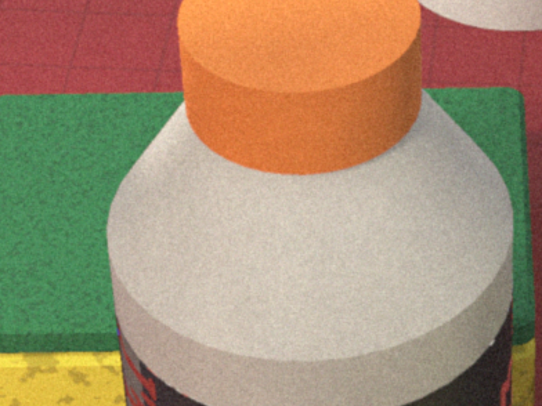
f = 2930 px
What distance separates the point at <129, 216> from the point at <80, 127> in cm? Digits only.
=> 10.4
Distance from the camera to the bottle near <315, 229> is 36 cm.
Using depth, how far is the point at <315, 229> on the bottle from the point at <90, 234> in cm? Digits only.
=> 10.5
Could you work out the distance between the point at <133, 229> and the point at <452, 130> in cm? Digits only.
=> 4.3
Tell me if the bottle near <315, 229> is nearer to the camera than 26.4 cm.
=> No.
